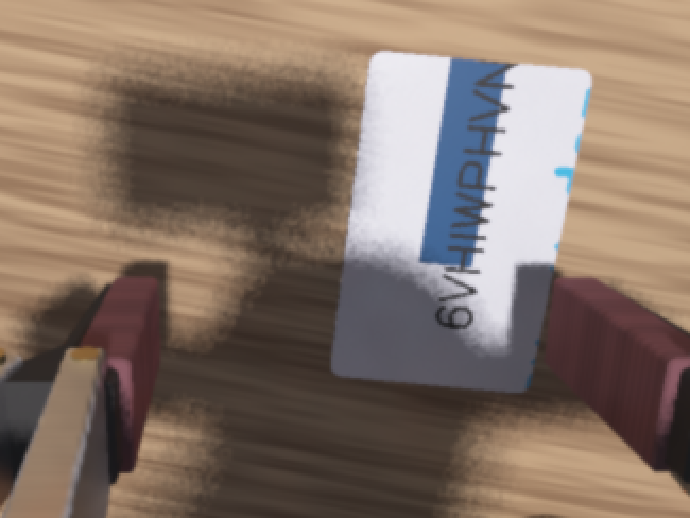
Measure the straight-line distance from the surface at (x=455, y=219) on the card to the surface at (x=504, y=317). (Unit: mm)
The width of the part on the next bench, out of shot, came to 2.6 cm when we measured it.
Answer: 30 mm
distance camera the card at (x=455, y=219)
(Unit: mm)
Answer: 179 mm
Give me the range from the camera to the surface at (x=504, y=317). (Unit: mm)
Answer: 188 mm
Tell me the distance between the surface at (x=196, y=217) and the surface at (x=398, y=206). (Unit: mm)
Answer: 52 mm
